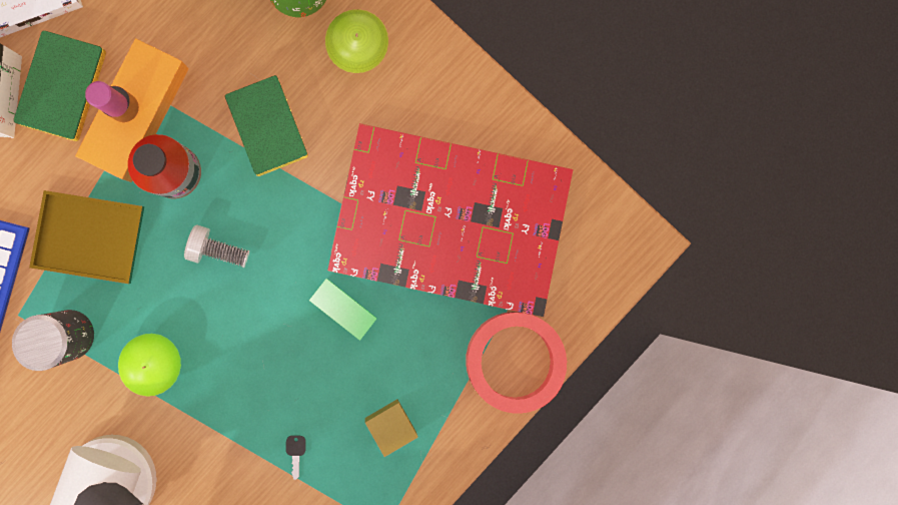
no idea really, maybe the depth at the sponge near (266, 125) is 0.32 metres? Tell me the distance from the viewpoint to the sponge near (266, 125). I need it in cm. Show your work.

Real size: about 5.9 cm
Edges: (240, 135), (293, 115)
Apparent size = sqrt((293 - 240)^2 + (135 - 115)^2) = 57 px
Focal length: about 1270 px
Distance from the camera = focal length * real size / apparent size = 1270 * 5.9 / 57 = 131.5 cm
